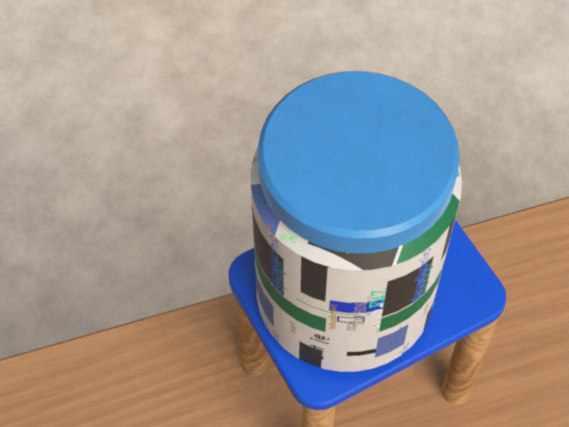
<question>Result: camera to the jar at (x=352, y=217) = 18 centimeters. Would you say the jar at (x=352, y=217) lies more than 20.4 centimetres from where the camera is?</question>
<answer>No.</answer>
